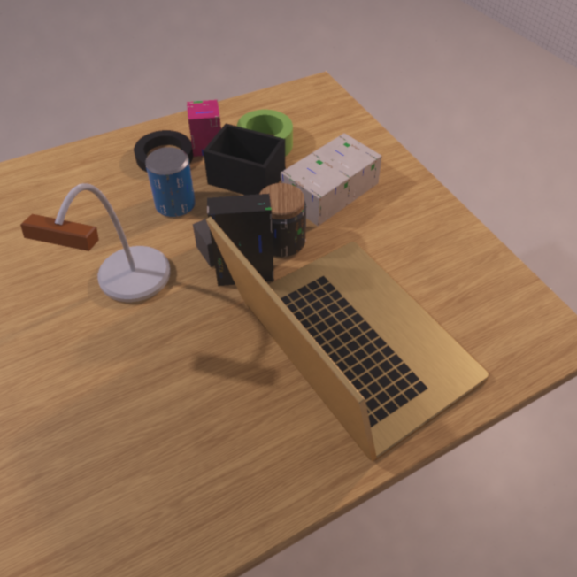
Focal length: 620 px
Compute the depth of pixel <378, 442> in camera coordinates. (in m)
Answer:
0.861 m
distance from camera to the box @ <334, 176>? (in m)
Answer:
1.124 m
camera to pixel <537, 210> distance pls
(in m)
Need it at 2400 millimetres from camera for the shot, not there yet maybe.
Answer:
2.472 m
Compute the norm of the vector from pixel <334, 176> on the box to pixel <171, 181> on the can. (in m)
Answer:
0.289 m
